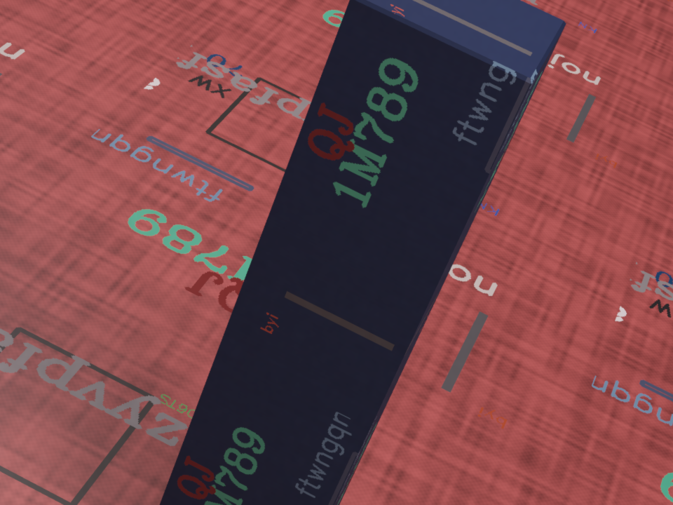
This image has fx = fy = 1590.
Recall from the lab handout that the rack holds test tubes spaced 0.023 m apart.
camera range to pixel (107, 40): 0.681 m
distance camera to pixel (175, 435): 0.505 m
